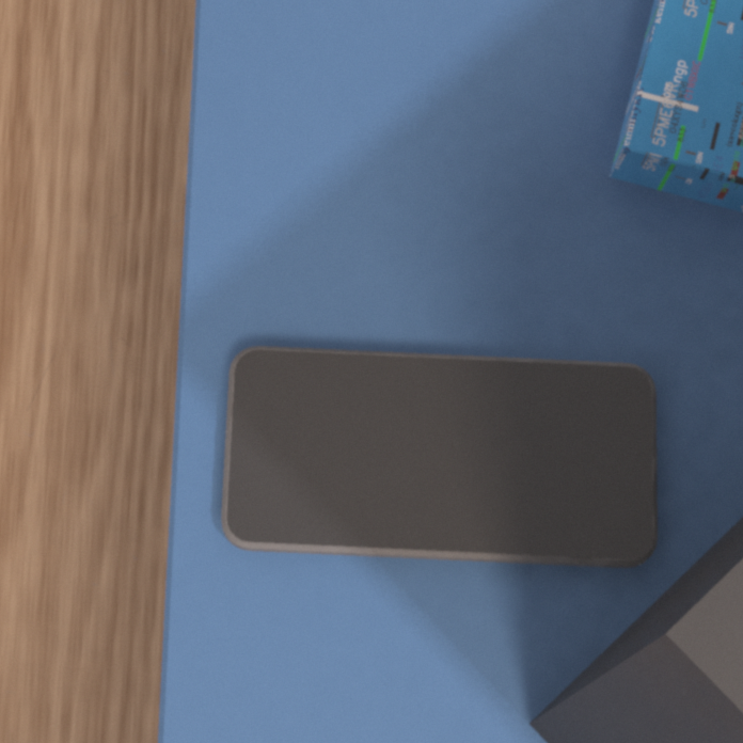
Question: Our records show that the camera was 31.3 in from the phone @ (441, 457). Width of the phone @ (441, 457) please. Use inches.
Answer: 3.6 in

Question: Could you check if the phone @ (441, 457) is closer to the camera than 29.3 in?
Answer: No

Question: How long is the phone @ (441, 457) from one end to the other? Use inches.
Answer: 7.5 in

